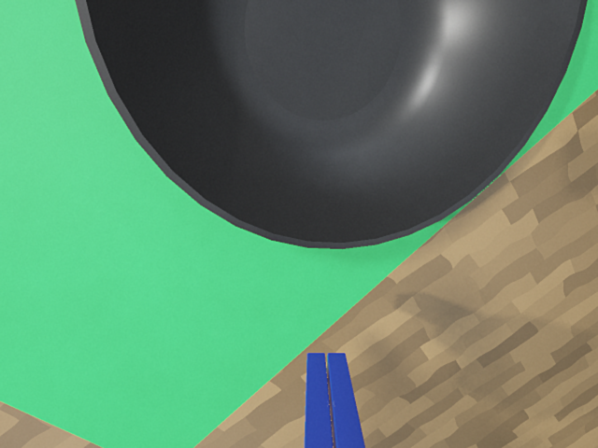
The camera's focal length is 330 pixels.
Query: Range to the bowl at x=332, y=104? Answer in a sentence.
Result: It's roughly 0.163 m from the lens.
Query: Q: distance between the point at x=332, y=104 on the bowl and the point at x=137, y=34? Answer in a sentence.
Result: That's roughly 0.088 m.
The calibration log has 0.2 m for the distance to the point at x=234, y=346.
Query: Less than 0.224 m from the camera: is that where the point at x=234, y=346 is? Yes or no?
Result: Yes
